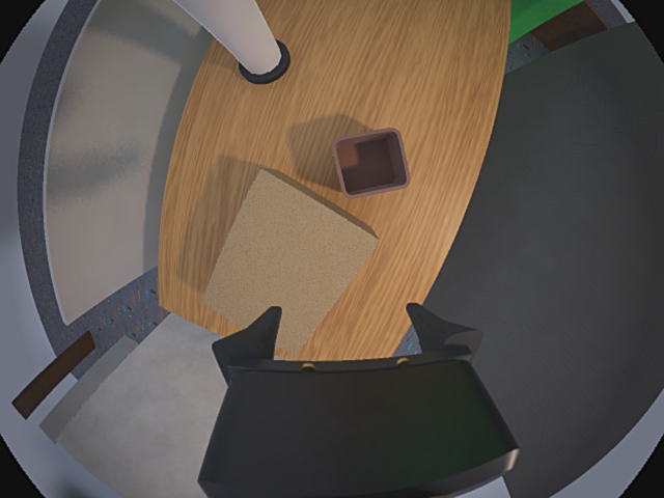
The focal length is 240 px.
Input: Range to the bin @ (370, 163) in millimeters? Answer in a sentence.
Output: I'd say 362 millimetres.
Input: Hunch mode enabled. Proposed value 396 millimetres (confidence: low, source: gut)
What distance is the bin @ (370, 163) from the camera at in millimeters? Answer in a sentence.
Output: The depth is 362 millimetres.
